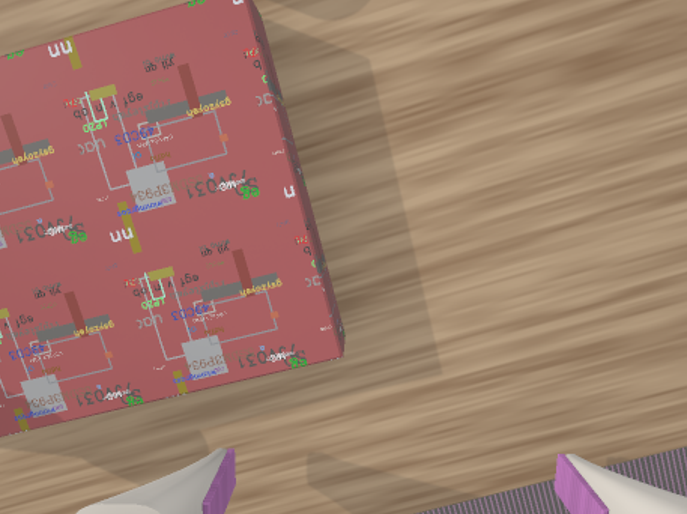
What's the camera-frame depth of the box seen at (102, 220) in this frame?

Close to 13.8 cm.

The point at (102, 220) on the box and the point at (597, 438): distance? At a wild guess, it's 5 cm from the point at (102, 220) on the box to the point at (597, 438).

Somewhere around 18.8 cm.

